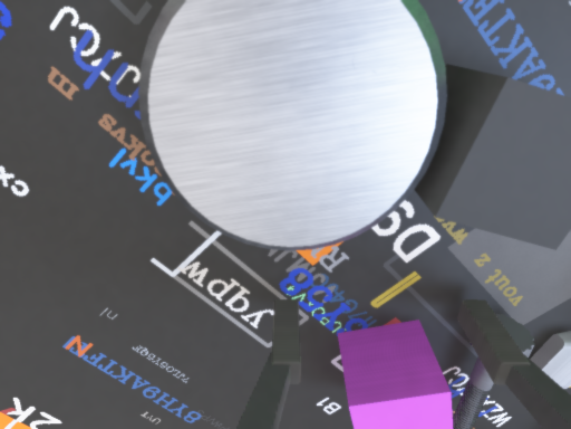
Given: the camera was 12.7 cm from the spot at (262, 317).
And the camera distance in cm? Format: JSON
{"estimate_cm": 12.7}
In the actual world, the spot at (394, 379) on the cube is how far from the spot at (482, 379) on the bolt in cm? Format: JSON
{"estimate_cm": 3.7}
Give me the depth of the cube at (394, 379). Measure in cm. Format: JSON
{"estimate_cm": 10.9}
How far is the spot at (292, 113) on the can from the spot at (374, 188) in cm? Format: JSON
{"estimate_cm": 2.3}
